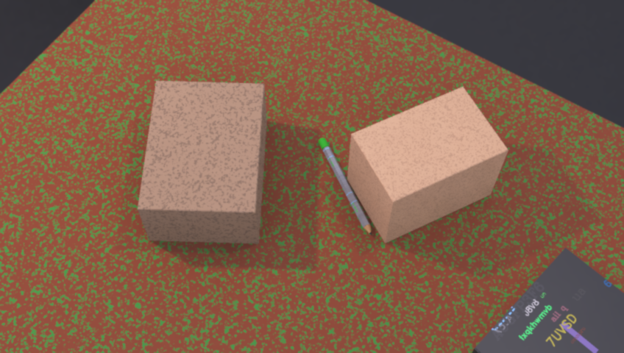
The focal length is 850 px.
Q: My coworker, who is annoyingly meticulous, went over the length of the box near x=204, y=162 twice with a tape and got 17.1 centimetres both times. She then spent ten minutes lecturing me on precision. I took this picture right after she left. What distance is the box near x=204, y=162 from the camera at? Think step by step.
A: Physical size = 17.1 cm (from the question)
Opposite edges: (197, 241), (207, 82)
Apparent size = sqrt((207 - 197)**2 + (241 - 82)**2) = 159 px
Distance = focal length * physical size / apparent size = 850 * 17.1 / 159 = 91.4 cm
